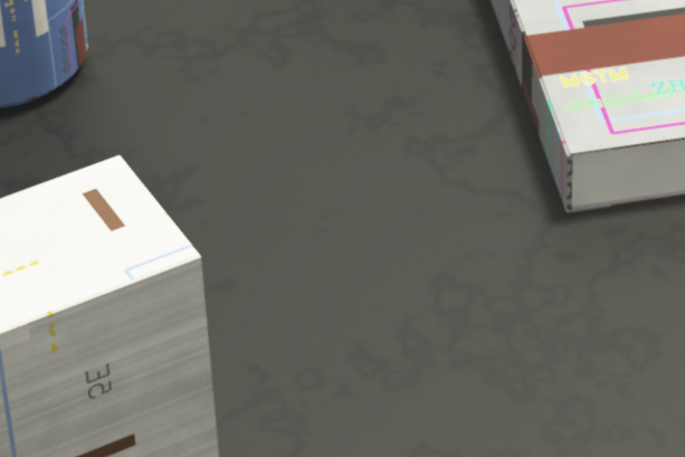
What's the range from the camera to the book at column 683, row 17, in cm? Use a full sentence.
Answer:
Measured from the camera, the book at column 683, row 17 is 122.9 cm away.
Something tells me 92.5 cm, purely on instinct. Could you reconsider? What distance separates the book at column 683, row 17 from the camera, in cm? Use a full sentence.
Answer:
The book at column 683, row 17 sits 122.9 cm from the camera.
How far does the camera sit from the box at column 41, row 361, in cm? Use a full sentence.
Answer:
The depth of the box at column 41, row 361 is 101.8 cm.
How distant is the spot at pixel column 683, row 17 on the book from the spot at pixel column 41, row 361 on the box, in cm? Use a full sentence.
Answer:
In the real scene, the spot at pixel column 41, row 361 on the box and the spot at pixel column 683, row 17 on the book are separated by 33.3 cm, point to point.
